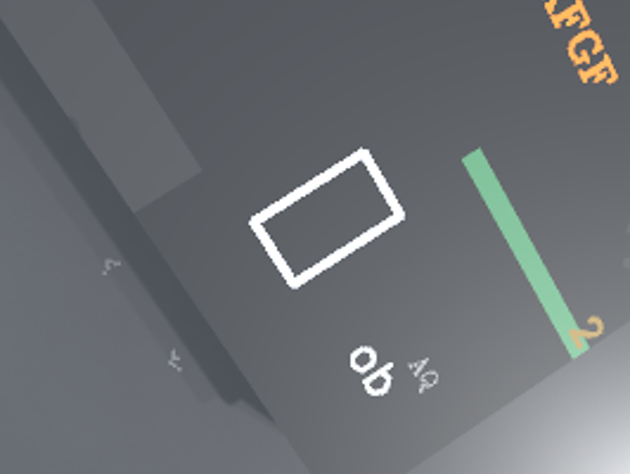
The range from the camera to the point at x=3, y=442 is 6 in.
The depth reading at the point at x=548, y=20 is 6 in.
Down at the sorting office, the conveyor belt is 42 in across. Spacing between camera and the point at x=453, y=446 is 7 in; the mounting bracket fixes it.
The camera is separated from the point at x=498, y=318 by 6 in.
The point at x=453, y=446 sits 7 in from the camera.
